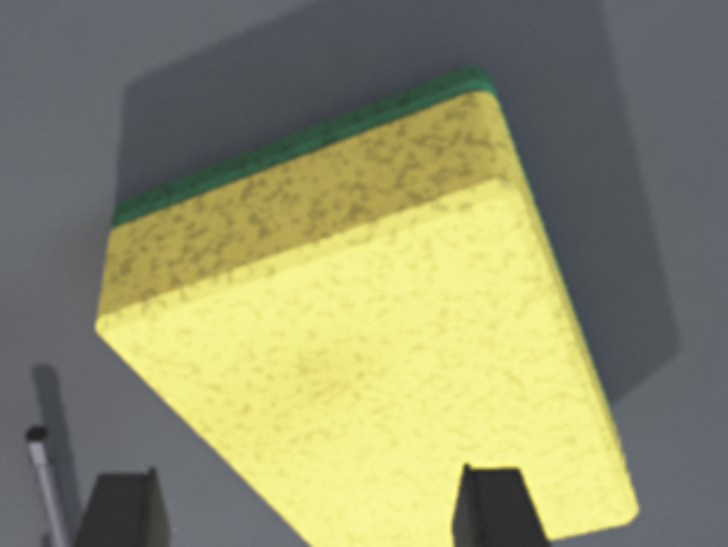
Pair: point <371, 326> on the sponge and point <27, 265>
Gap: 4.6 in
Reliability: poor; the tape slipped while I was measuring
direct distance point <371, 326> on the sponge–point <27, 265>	3 in.
